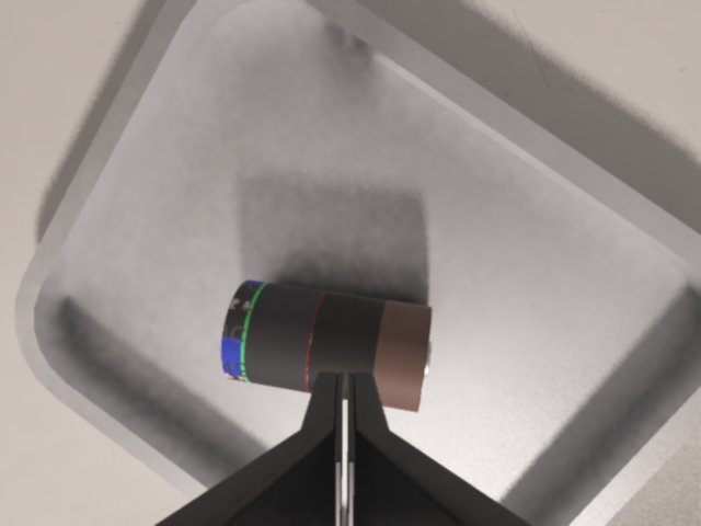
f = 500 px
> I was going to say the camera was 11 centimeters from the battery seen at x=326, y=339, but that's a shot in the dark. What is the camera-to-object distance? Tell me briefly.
14.5 centimeters, roughly.
